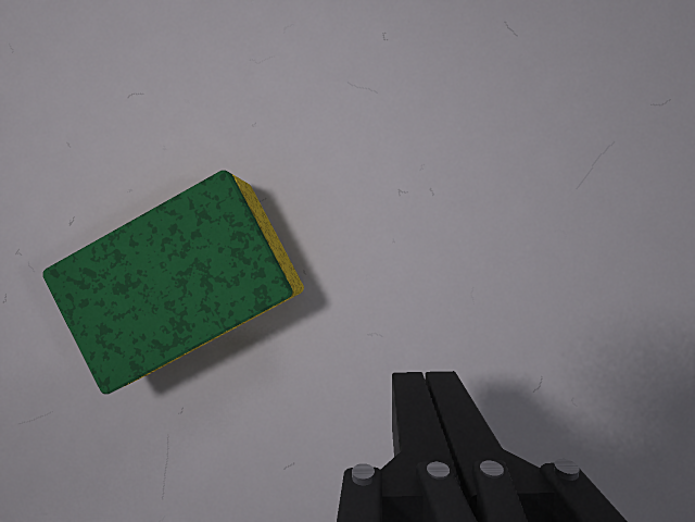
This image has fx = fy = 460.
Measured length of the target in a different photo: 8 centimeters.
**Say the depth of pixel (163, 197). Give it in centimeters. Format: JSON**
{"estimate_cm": 23.2}

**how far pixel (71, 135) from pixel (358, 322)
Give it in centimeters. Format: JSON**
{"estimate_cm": 17.7}

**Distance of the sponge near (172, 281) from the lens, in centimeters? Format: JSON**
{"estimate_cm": 19.5}

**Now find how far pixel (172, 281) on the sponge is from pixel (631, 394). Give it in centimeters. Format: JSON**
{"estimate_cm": 21.8}

